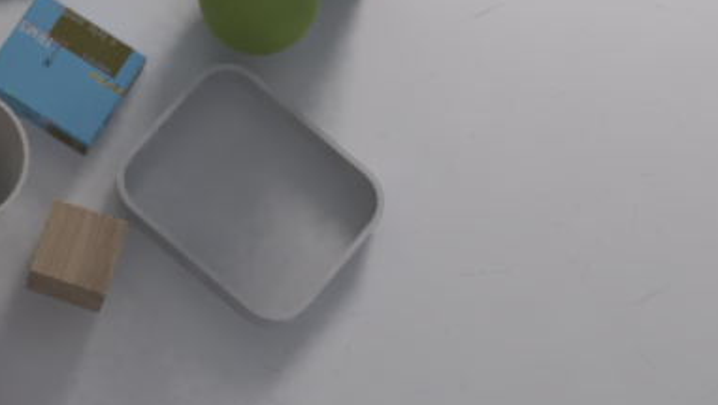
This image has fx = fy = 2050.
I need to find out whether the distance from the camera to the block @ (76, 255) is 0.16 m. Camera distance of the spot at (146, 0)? 1.36 m
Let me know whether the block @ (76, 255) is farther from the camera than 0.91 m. yes
